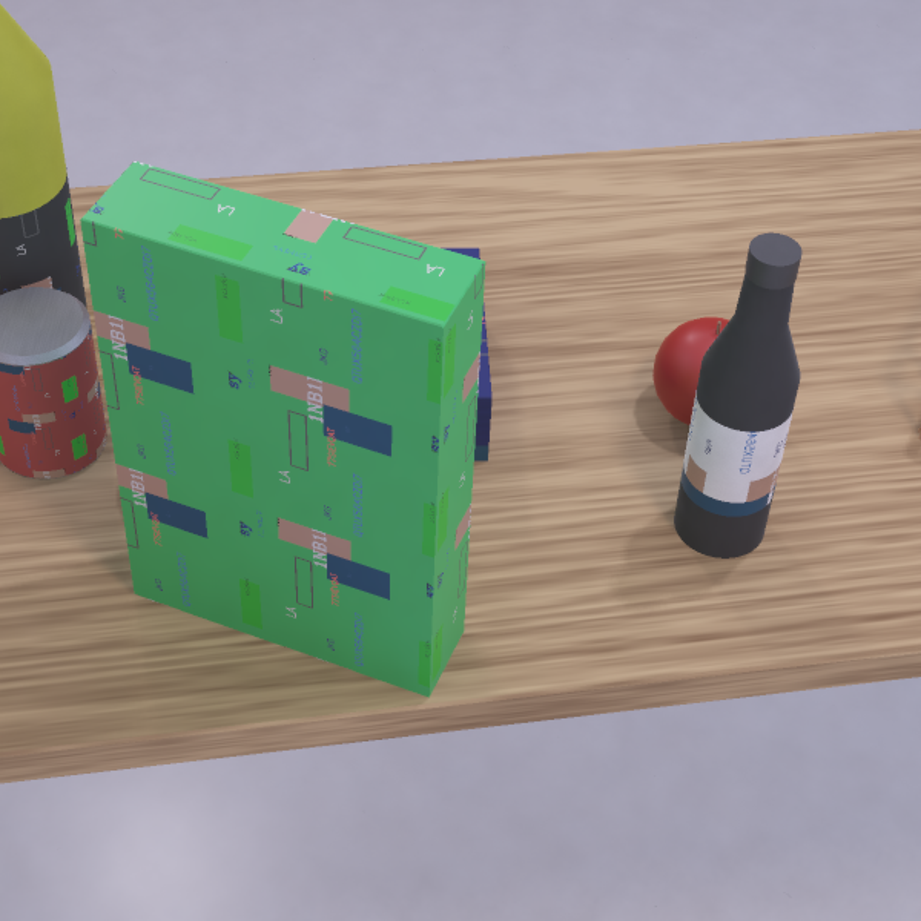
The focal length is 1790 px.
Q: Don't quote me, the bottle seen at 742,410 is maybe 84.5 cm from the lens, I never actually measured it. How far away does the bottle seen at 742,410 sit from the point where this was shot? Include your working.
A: Physical size ≈ 5.7 cm
Edges: (698, 384), (792, 406)
Size in the image = √((792 − 698)² + (406 − 384)²) = 97 px
Distance from the camera = focal length × physical size ÷ size in the image = 1790 × 5.7 ÷ 97 = 105.2 cm
